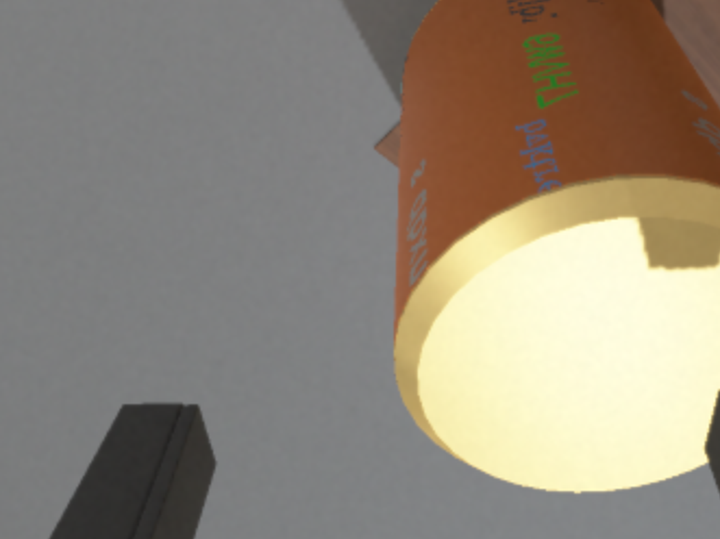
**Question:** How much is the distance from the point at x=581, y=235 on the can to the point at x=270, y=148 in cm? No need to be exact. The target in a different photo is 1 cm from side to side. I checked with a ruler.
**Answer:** 14 cm

